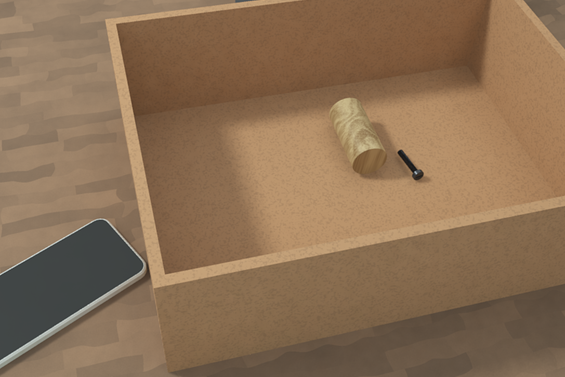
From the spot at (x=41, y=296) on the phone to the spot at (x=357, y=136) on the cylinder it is 32 cm.
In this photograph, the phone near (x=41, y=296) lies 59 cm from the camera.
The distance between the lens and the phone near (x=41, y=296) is 59 cm.
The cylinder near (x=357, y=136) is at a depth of 68.9 cm.
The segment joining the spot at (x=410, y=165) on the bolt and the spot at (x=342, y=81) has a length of 14.1 cm.
